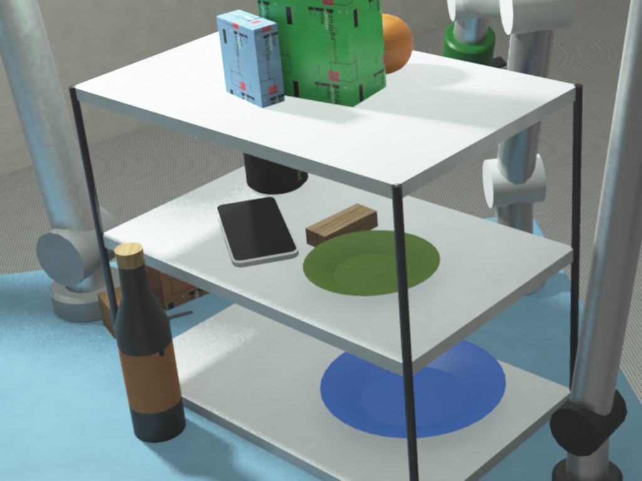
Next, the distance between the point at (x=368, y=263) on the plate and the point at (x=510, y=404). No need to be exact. 0.23 meters.
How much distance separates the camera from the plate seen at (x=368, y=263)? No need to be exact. 1.27 meters.
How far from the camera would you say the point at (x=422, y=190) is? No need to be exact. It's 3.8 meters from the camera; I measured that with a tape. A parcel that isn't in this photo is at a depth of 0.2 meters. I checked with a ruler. 3.8 meters.
